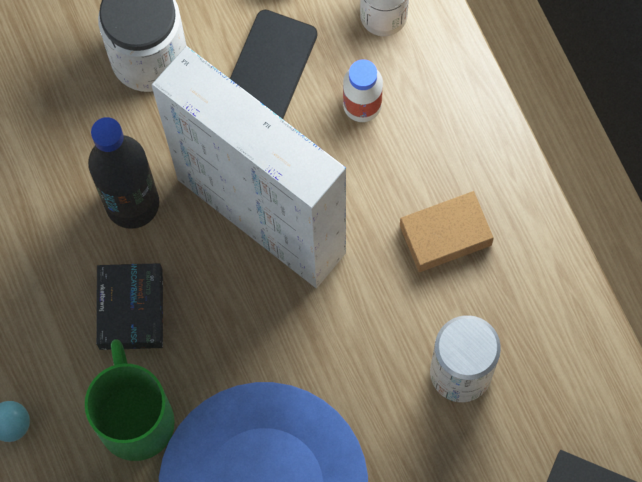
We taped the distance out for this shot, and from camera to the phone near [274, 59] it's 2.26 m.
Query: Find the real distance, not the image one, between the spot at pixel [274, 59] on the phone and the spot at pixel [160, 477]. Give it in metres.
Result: roughly 0.52 m
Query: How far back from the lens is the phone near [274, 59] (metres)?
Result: 2.26 m
